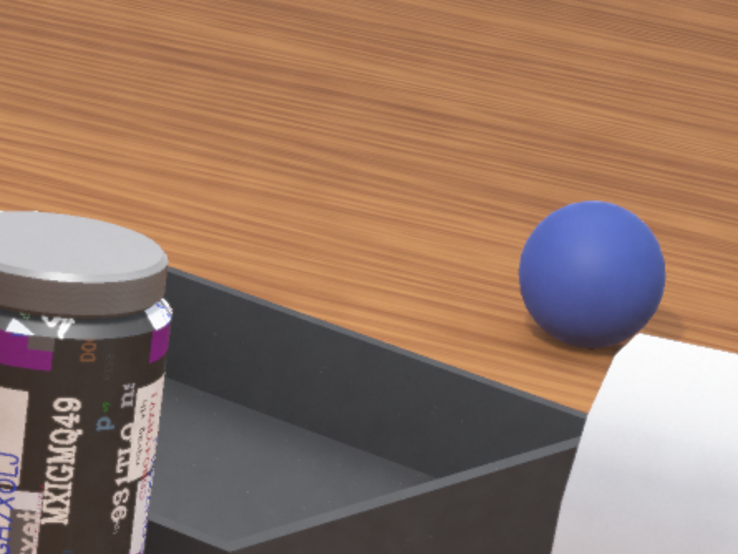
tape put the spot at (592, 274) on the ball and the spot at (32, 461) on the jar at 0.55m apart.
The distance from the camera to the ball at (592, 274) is 1.86m.
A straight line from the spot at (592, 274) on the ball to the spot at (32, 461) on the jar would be 0.55m long.
